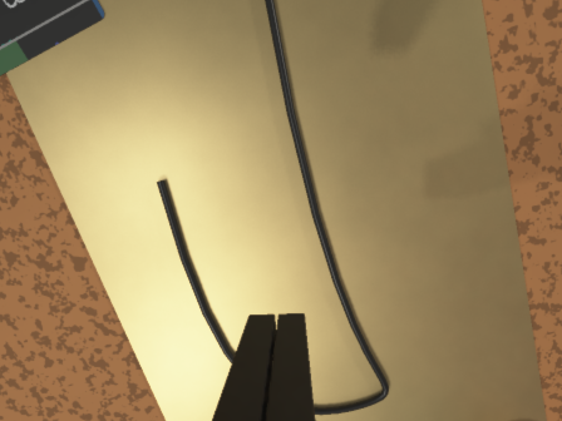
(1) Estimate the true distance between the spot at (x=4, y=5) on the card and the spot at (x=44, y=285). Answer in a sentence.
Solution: That's roughly 15.3 cm.
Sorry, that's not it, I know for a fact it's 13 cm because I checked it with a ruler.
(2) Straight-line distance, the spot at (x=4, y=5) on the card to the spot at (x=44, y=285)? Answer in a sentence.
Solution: It comes to 13 cm.
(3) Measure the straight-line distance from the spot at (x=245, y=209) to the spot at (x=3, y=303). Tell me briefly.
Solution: 13.7 cm
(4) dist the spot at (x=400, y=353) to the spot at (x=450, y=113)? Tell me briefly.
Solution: Straight line: 12.8 cm.
